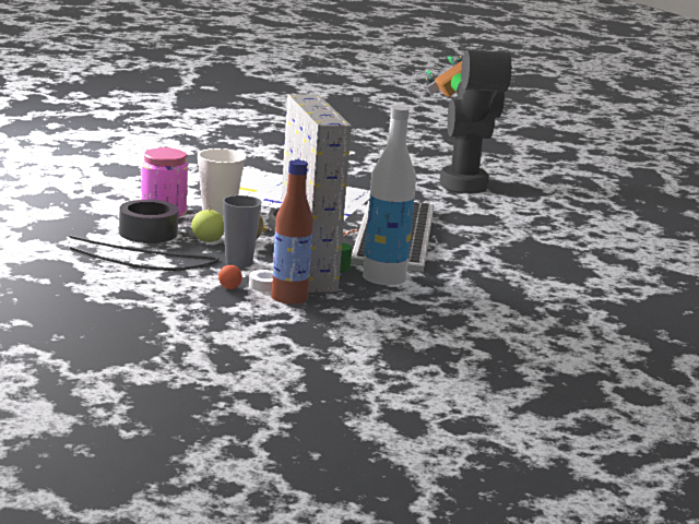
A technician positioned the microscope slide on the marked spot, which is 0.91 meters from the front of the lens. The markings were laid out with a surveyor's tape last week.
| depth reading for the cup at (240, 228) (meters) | 2.27 |
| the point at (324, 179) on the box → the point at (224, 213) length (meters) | 0.22 |
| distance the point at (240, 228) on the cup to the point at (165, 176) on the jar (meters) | 0.28 |
